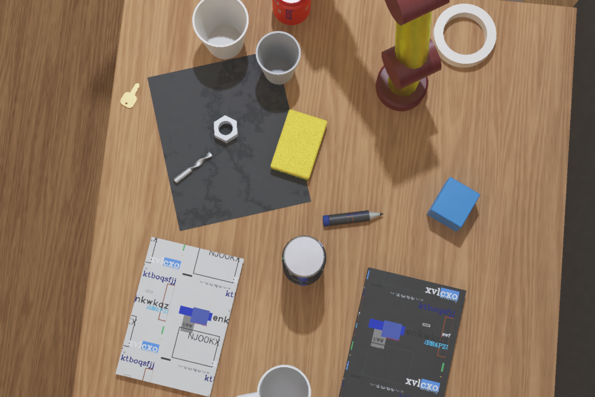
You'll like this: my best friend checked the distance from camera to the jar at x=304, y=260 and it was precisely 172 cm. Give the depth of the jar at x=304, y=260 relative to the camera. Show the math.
Depth = 172.0 cm (as stated)
No estimate is needed, so the answer is 172.0 cm.
